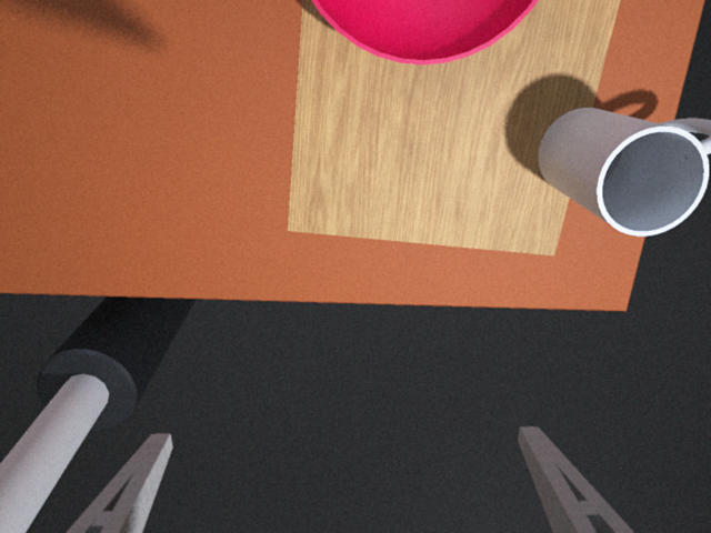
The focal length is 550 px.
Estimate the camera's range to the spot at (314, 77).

43.1 cm

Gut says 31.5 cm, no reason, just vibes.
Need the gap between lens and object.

43.1 cm

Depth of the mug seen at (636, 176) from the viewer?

43 cm

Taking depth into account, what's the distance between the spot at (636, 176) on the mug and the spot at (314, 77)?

26.2 cm

